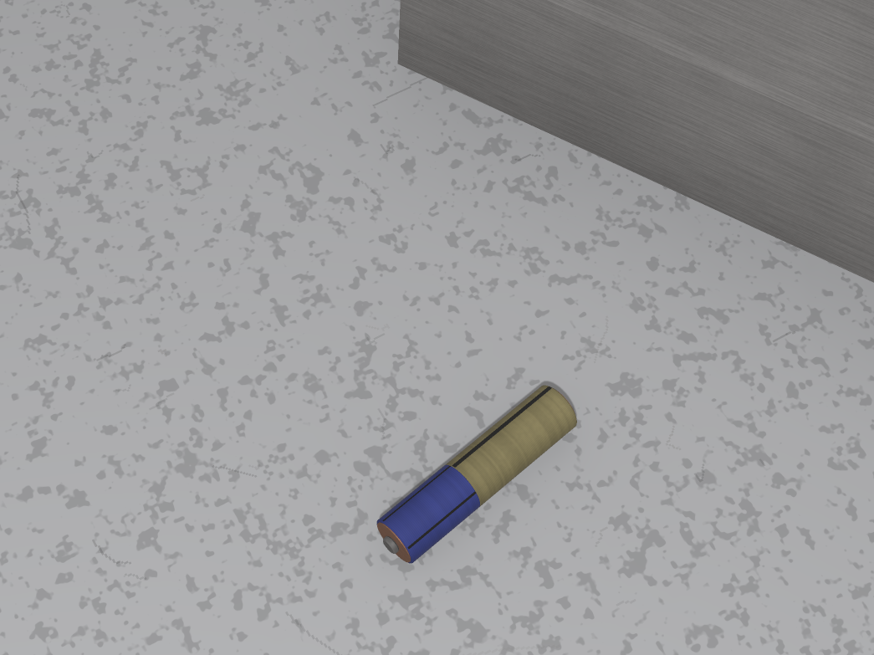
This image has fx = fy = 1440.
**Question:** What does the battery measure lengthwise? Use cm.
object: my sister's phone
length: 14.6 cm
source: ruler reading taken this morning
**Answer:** ~4.6 cm

